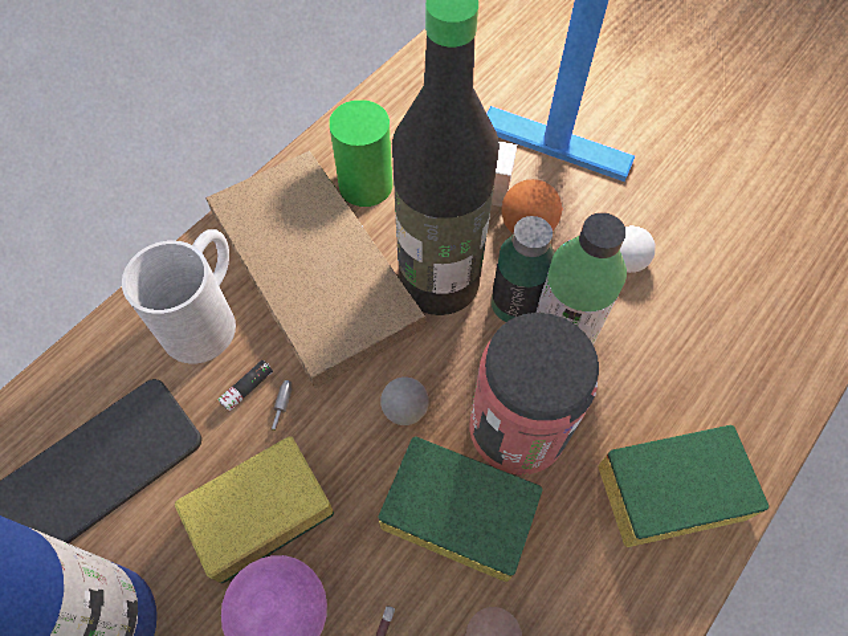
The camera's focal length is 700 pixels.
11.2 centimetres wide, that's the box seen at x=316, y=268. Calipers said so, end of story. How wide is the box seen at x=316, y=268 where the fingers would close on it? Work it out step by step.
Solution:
Physical span = 11.2 cm (given)
So the width is 11.2 cm.
